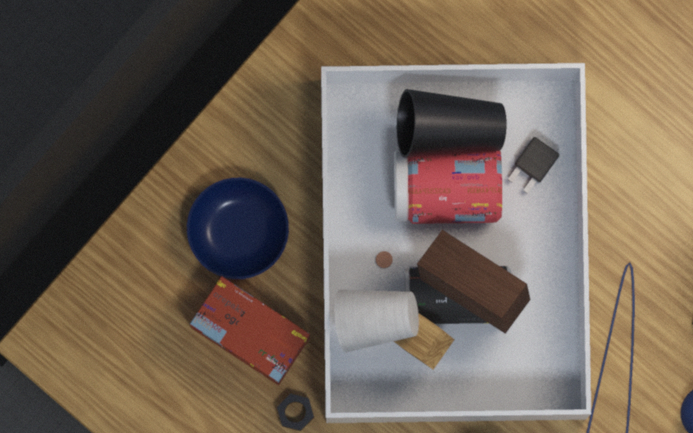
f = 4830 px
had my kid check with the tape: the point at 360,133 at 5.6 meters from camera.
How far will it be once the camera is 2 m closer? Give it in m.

3.6 m

